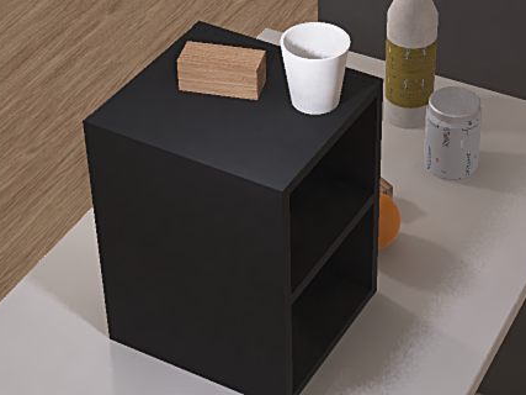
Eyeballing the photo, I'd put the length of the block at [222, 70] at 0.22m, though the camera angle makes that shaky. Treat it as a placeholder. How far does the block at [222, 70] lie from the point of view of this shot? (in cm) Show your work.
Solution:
Actual size ~ 10.1 cm
Endpoints: (178, 65), (265, 75)
Size in pixels = sqrt((265 - 178)**2 + (75 - 65)**2) = 88 px
Focal length ~ 1410 px
Distance = focal length * actual size / size in pixels = 1410 * 10.1 / 88 = 161.8 cm
